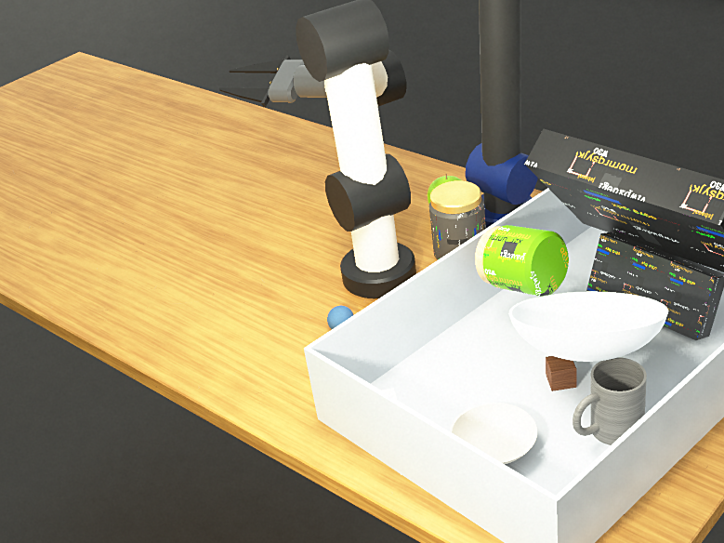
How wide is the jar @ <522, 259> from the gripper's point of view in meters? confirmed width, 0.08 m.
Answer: No need to estimate: it's 0.08 m.
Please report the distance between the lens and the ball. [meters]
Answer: That's 1.42 m.
